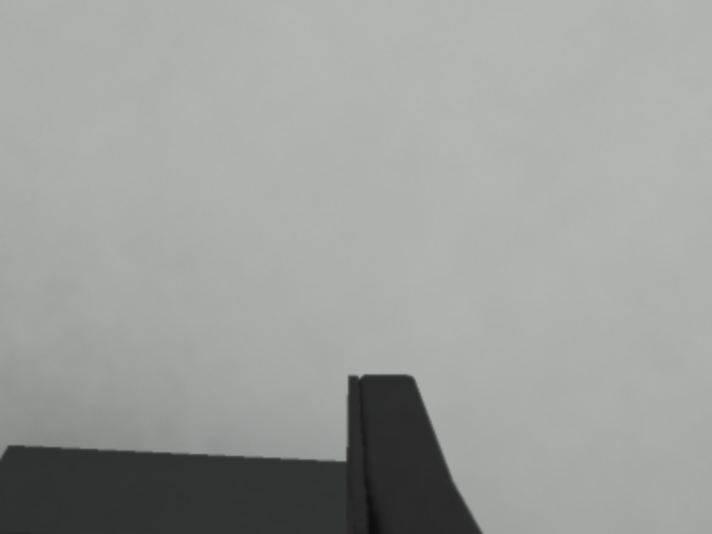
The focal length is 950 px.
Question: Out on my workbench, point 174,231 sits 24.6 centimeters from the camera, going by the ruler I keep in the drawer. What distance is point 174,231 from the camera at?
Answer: 24.6 centimeters

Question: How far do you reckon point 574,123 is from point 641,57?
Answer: about 2.2 centimeters

